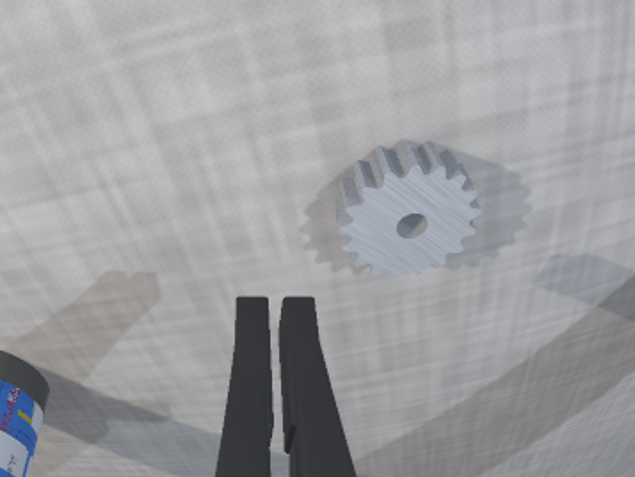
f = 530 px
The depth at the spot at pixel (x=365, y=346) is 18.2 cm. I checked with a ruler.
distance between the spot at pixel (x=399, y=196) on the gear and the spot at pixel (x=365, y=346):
7.4 cm
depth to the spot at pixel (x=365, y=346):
18.2 cm
